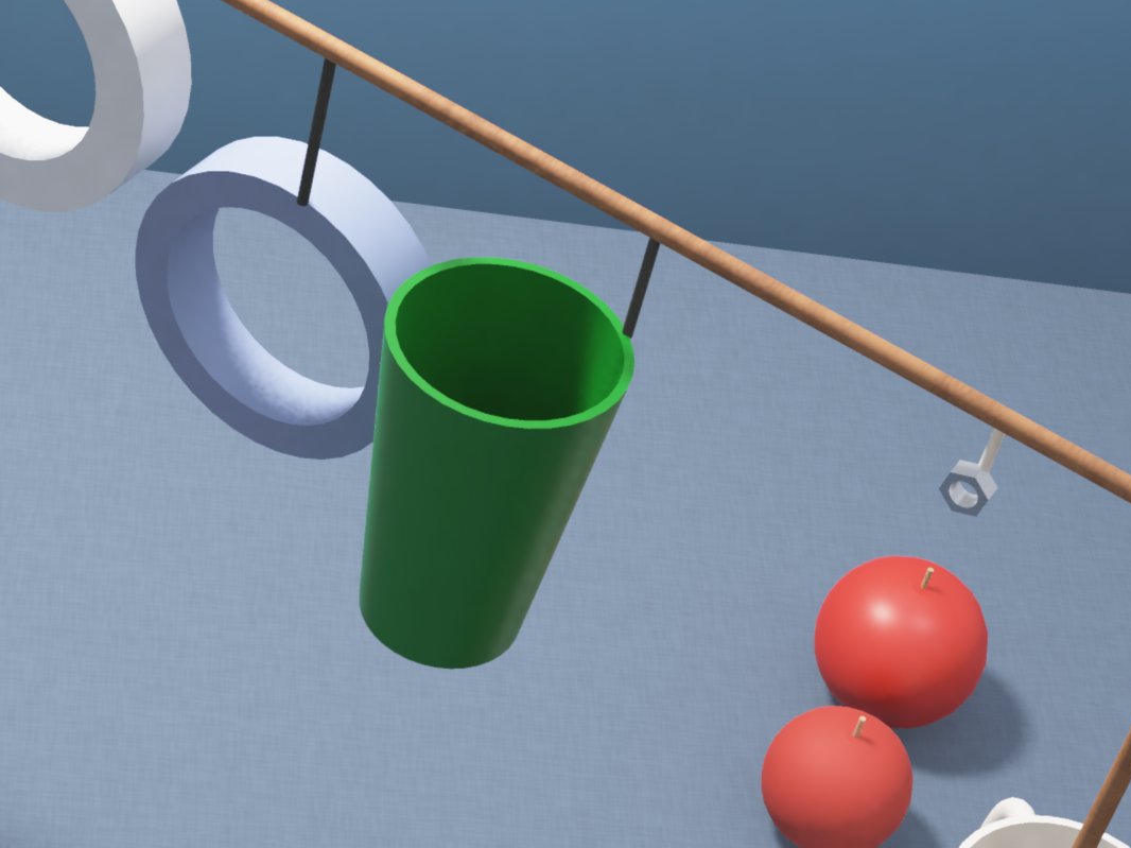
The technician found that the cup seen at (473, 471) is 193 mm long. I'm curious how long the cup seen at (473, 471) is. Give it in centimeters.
19.3 centimeters
